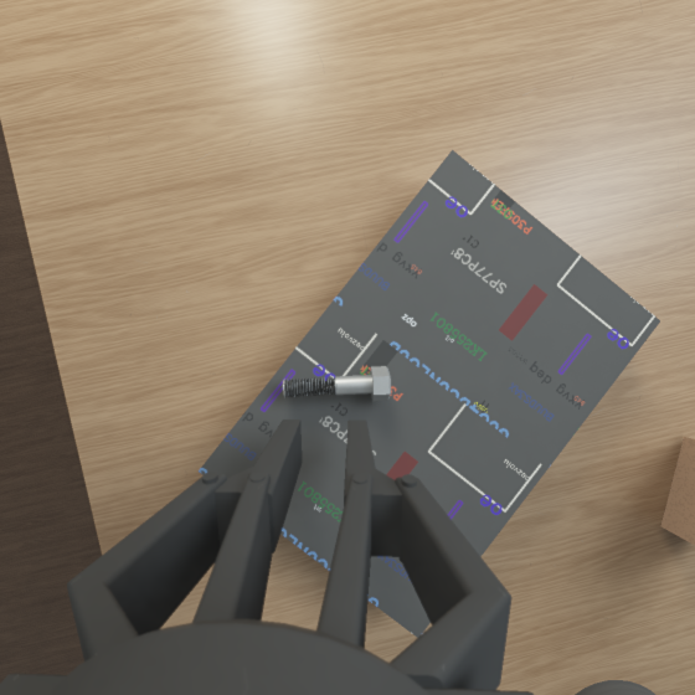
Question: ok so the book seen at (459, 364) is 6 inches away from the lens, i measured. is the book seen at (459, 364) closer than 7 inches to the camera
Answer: Yes.

